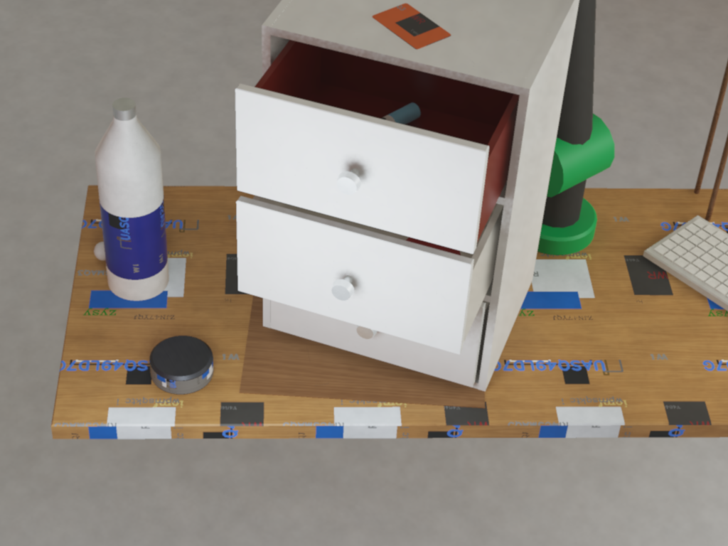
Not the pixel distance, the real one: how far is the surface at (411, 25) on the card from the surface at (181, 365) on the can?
About 0.55 m
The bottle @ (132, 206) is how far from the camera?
About 1.93 m
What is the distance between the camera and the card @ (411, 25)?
About 1.7 m
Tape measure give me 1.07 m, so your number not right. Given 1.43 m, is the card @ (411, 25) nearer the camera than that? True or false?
True
